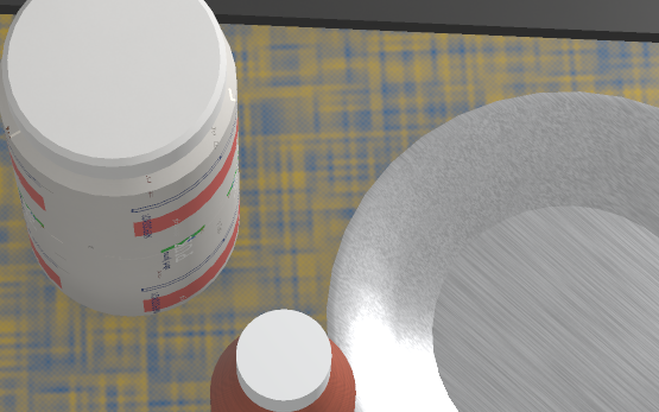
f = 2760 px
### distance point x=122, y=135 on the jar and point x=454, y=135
7.1in

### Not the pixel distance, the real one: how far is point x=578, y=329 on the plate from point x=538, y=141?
2.8in

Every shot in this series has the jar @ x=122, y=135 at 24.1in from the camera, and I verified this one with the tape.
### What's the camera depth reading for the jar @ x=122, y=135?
24.1in

